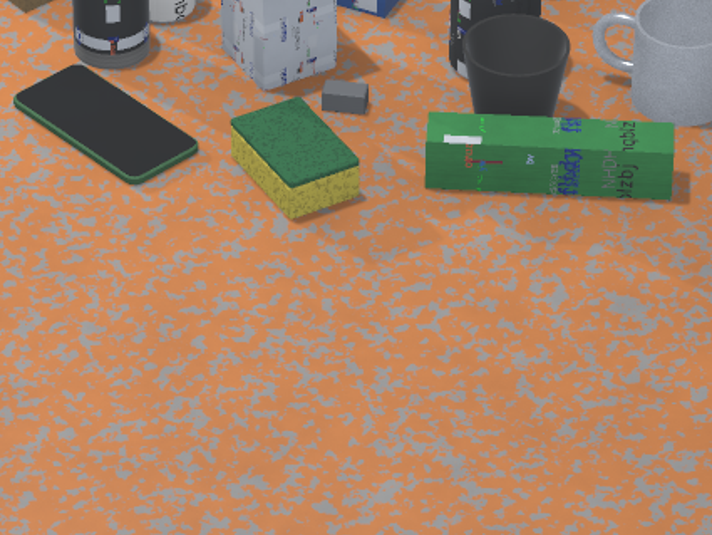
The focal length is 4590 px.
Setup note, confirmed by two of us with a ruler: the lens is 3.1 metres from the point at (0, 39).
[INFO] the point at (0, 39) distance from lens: 3.1 metres.
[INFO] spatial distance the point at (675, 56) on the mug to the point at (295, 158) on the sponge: 0.3 metres.
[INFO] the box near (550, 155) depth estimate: 3 metres.
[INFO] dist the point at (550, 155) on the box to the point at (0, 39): 0.4 metres.
